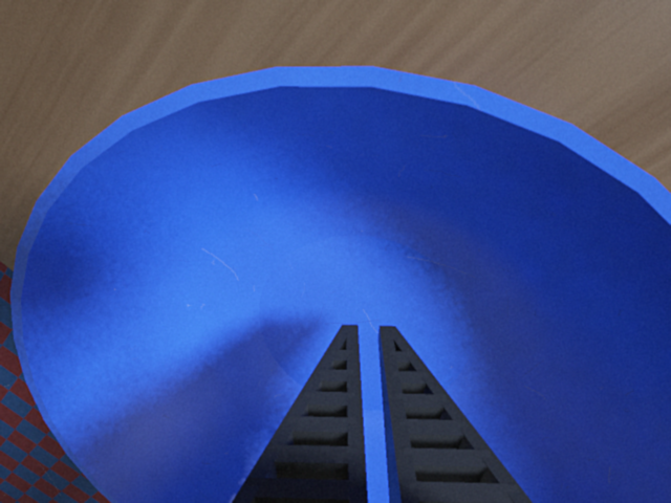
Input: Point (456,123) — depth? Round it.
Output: ~0.08 m.
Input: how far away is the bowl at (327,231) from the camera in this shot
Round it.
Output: ~0.14 m.
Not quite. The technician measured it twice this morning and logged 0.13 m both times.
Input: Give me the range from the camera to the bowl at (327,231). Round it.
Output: 0.13 m.
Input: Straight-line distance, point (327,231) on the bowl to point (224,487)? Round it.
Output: ~0.11 m.
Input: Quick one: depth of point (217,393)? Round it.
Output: ~0.16 m.
